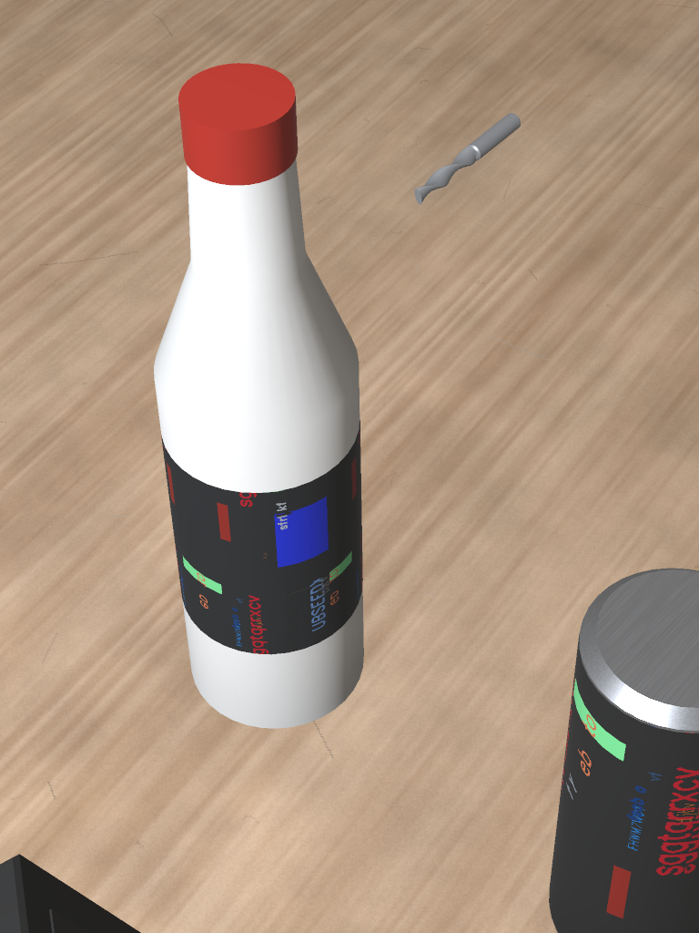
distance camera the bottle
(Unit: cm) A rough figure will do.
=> around 51 cm
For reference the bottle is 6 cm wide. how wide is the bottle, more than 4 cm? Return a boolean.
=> true
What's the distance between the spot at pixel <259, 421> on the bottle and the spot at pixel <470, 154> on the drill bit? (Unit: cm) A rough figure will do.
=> around 36 cm
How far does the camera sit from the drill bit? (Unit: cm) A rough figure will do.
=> around 84 cm
